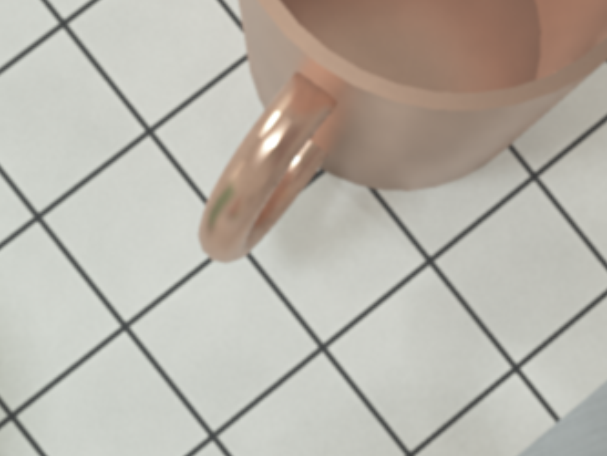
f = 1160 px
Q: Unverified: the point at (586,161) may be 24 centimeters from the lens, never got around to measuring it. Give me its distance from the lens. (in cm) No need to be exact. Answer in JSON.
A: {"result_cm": 31}
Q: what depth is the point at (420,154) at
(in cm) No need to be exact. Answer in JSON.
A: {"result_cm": 24}
